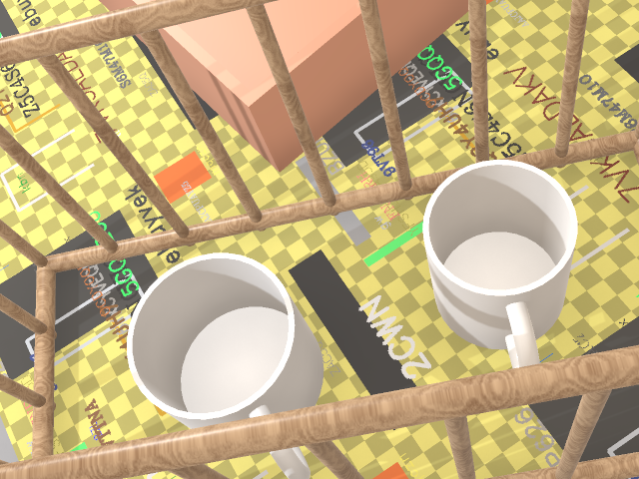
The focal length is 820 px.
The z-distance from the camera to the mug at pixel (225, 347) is 485mm.
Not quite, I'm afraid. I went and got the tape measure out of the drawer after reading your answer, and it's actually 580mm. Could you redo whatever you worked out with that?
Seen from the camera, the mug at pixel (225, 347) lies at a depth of 580mm.
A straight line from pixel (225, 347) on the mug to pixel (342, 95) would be 210mm long.
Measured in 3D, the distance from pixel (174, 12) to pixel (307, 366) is 230mm.
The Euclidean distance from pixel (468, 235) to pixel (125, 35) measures 276mm.
